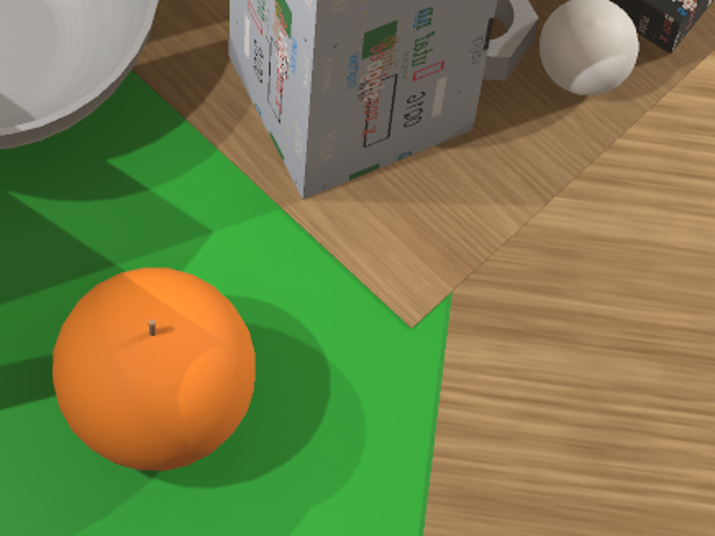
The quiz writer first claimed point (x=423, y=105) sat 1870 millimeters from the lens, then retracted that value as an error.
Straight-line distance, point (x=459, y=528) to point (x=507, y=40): 793 millimeters.
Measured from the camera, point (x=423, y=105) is 1098 millimeters away.
